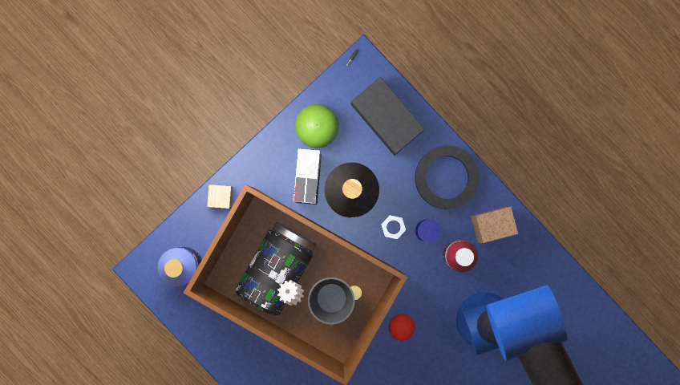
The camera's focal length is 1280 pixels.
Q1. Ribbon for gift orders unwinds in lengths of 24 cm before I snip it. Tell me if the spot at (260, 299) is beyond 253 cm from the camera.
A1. No.

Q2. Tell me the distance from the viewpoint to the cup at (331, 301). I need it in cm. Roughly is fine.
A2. Approximately 227 cm.

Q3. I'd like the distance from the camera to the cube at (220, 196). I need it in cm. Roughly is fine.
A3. Approximately 224 cm.

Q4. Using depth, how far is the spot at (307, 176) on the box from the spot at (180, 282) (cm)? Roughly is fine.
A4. Approximately 28 cm.

